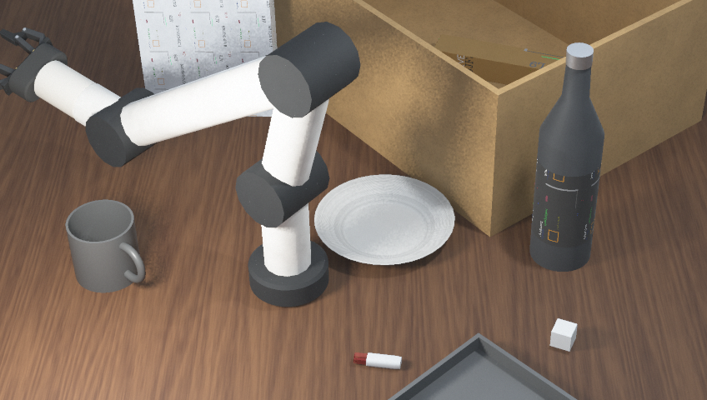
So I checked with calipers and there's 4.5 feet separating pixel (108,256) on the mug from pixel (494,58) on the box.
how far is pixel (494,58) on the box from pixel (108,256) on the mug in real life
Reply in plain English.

Using the given value, 4.5 feet.

